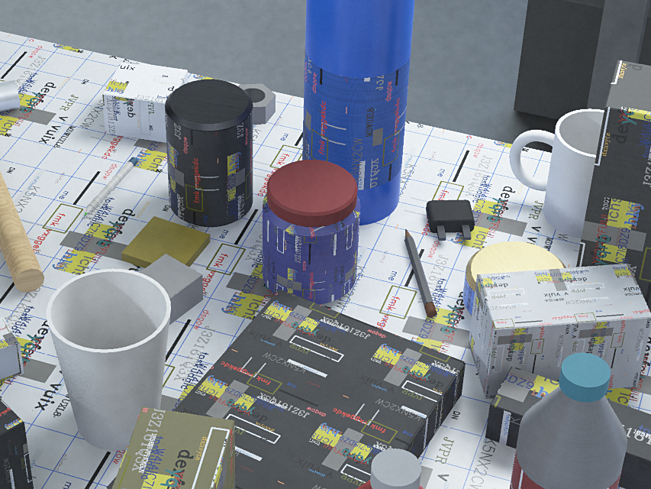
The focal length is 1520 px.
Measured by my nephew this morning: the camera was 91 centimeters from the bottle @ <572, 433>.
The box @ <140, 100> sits 135.1 centimeters from the camera.
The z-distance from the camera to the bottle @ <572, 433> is 91 centimeters.
